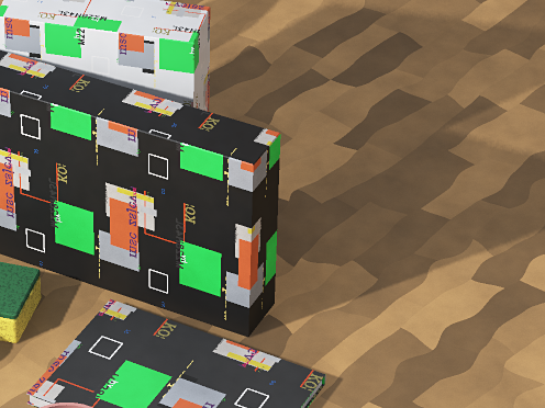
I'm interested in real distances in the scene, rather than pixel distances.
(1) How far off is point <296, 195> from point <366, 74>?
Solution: 22 cm
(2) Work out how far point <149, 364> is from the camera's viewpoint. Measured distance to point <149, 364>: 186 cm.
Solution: 186 cm
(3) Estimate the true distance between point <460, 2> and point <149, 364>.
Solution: 63 cm
